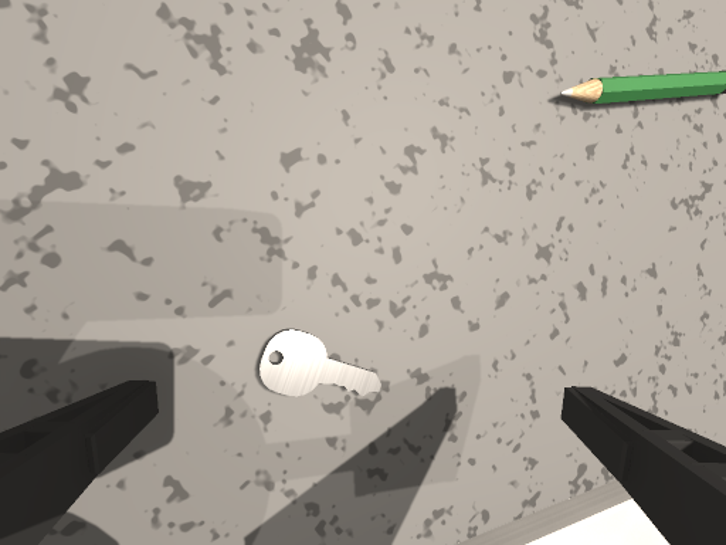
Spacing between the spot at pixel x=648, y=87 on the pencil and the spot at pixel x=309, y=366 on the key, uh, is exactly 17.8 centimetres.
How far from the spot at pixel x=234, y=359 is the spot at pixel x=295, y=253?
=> about 3.8 centimetres
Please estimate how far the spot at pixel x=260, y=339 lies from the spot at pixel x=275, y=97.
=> about 7.7 centimetres
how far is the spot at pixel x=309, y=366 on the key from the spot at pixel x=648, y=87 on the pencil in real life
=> 17.8 centimetres
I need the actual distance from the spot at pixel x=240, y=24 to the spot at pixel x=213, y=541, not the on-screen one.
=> about 15.7 centimetres
